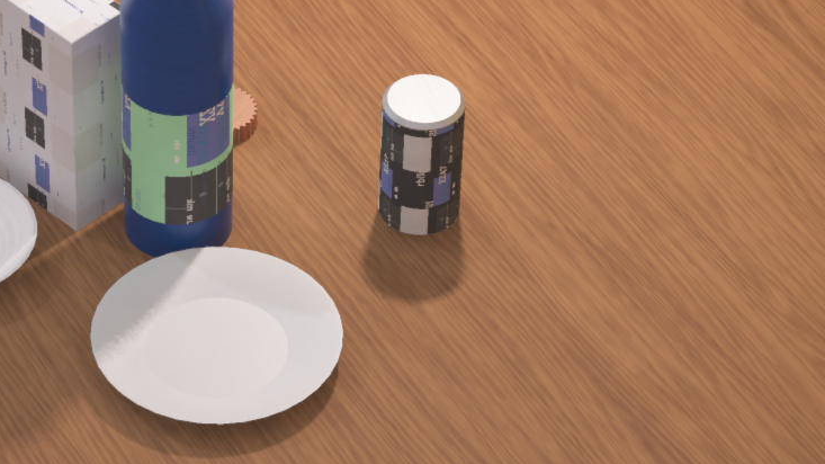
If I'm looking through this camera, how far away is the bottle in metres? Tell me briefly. That's 3.17 metres.
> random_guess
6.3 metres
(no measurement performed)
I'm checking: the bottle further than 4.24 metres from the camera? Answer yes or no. no
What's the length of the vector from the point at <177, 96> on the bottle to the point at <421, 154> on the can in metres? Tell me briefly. Roughly 0.21 metres.
